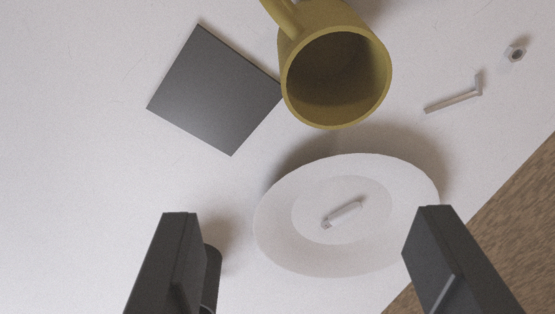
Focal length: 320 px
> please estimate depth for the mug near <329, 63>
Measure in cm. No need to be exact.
About 26 cm from the camera.
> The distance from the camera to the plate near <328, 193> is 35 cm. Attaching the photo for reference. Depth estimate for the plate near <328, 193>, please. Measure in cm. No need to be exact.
From what you told me, 35 cm.
